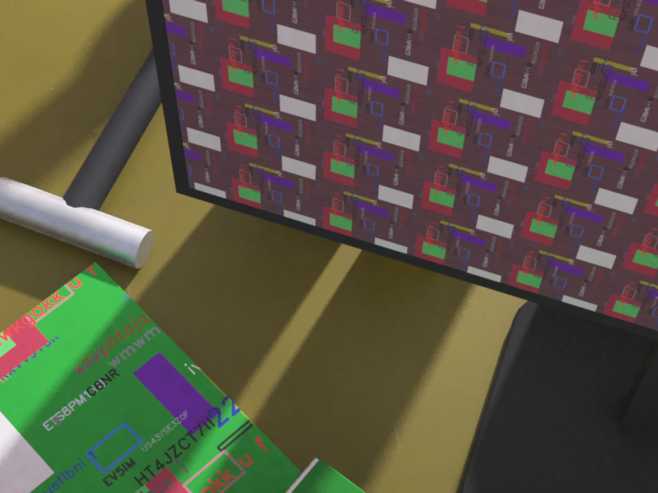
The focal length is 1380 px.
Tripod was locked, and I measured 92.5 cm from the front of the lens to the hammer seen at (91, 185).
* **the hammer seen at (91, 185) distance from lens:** 92.5 cm
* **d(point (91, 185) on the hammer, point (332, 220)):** 24.7 cm
